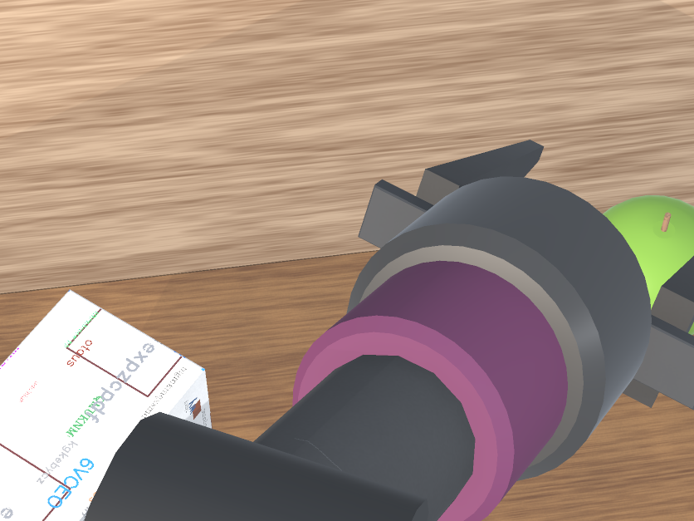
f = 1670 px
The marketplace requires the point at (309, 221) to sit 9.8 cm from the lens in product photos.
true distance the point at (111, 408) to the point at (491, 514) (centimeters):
16.5
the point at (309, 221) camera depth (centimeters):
100.7
